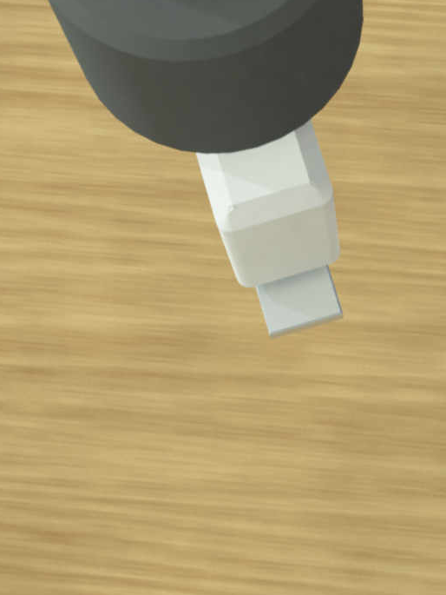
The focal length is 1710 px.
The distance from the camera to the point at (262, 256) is 390 millimeters.
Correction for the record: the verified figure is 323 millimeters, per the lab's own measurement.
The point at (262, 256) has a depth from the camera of 323 millimeters.
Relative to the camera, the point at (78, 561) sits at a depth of 538 millimeters.
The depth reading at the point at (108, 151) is 568 millimeters.
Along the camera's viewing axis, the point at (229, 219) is 301 millimeters out.
